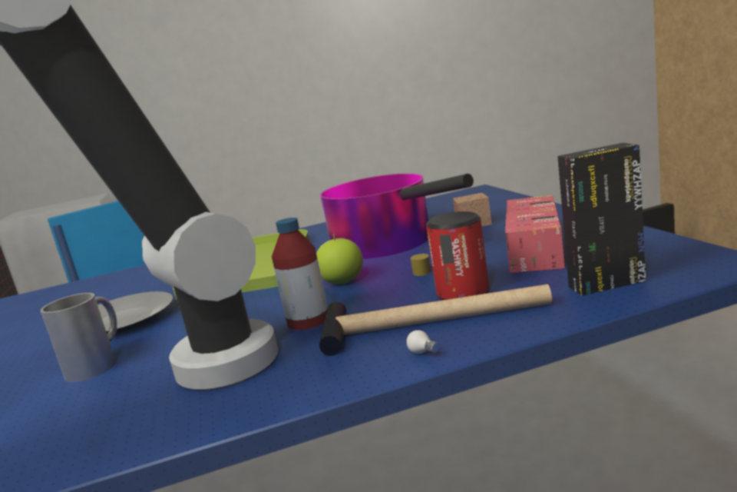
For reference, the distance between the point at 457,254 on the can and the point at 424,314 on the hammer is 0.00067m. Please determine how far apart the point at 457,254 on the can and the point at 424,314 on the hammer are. I think there's been a mix-up: it looks like 0.095m, not 0.00067m.
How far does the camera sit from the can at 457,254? The depth is 0.769m.
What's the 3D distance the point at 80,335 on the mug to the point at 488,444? I'd say 1.354m.
